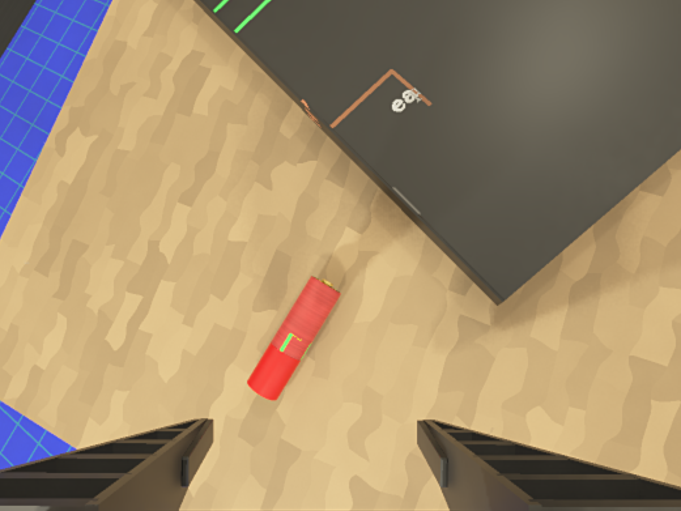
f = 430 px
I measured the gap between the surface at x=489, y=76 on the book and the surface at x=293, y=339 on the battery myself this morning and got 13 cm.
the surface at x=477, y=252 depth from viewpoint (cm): 16
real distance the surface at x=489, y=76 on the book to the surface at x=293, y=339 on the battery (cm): 13
